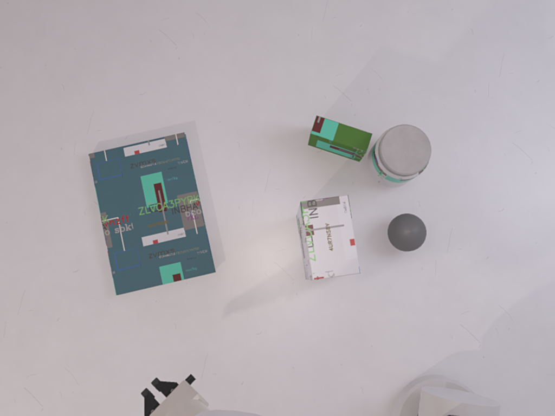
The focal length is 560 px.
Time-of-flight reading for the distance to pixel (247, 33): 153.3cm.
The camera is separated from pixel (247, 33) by 153.3cm.
